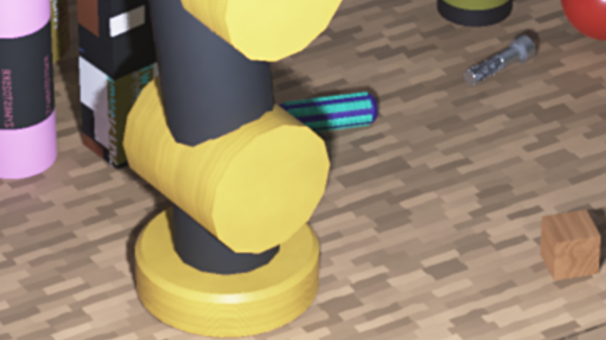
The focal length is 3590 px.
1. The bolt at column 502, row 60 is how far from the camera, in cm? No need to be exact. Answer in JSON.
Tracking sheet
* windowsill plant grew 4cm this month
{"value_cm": 257}
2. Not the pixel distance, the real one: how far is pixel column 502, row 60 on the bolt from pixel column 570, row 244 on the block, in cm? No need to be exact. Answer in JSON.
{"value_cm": 25}
